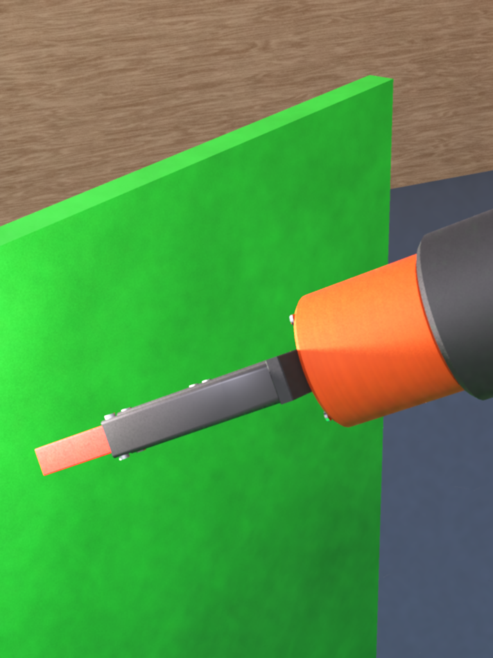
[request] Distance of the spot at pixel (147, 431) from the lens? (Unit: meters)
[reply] 0.517 metres
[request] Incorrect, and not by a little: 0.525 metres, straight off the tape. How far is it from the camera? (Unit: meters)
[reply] 0.525 metres
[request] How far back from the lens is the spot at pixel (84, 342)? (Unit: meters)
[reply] 0.718 metres
